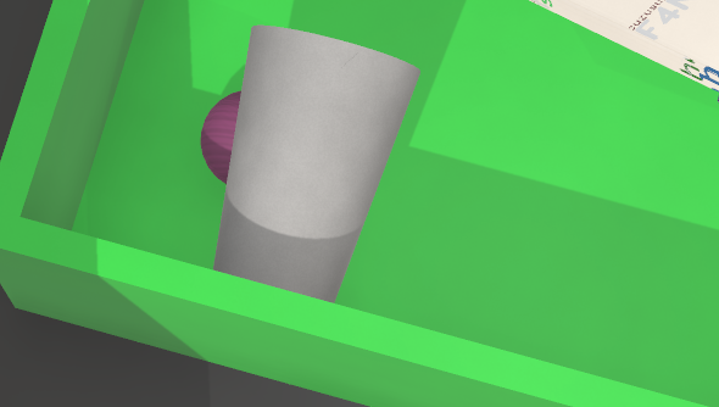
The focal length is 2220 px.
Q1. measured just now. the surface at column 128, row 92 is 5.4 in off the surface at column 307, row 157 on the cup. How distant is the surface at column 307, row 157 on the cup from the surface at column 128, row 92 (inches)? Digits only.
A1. 5.4

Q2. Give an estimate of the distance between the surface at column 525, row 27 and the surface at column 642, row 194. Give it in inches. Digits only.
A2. 3.6

